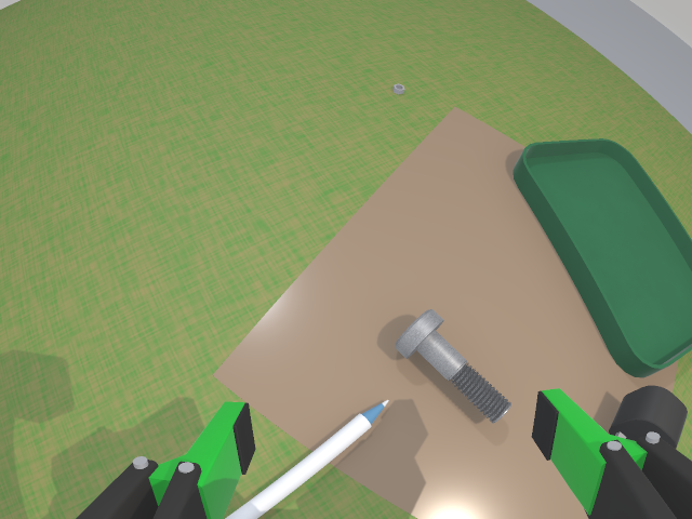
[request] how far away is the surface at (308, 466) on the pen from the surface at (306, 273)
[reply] About 0.117 metres
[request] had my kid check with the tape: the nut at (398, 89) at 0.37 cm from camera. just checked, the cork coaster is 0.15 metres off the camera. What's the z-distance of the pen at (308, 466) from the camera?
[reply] About 0.195 metres
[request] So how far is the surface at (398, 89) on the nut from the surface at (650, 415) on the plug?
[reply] About 0.331 metres
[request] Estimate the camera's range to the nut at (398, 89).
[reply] Roughly 0.368 metres. The 0.37 cm figure must have the wrong number or unit.
